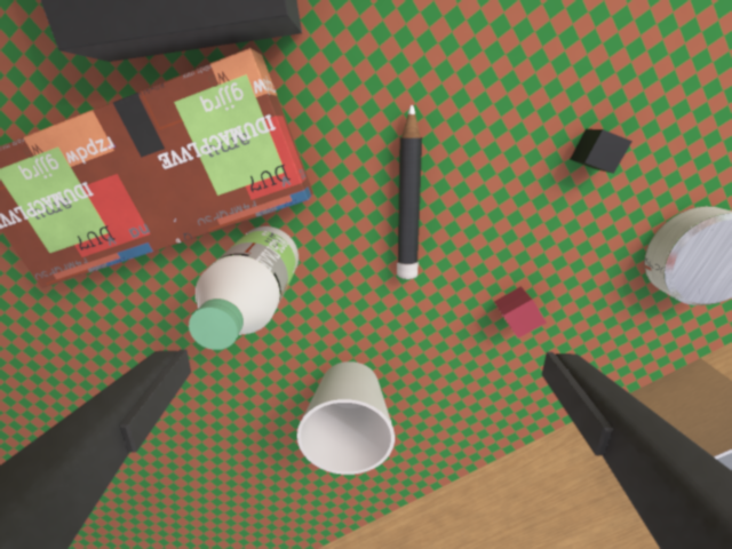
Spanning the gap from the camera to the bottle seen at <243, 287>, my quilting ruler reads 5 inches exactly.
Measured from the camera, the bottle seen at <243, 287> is 5 inches away.
